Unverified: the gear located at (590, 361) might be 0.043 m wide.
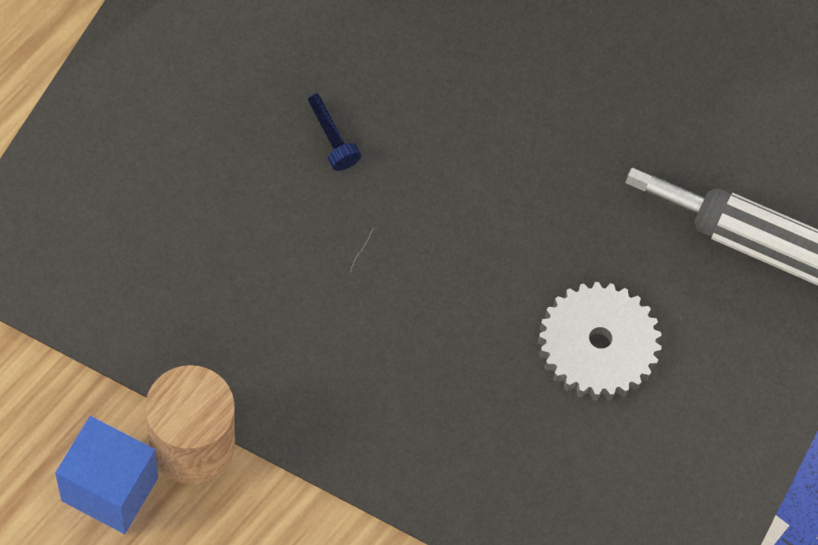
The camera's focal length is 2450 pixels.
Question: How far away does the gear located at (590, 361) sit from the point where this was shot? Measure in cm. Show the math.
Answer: True size ≈ 5.3 cm
Endpoints: (541, 321), (656, 362)
Size in pixels = sqrt((656 - 541)^2 + (362 - 321)^2) = 122 px
Depth = focal length * true size / size in pixels = 2450 * 5.3 / 122 = 106.4 cm
